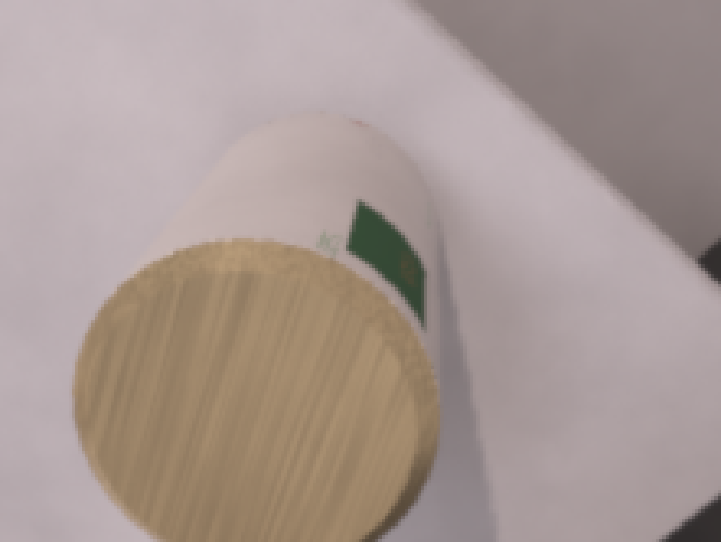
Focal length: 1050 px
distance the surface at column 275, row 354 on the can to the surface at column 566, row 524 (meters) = 0.176
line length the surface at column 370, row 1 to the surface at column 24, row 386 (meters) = 0.152
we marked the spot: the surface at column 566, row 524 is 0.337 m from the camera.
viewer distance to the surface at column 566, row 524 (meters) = 0.337
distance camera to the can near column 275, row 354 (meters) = 0.185
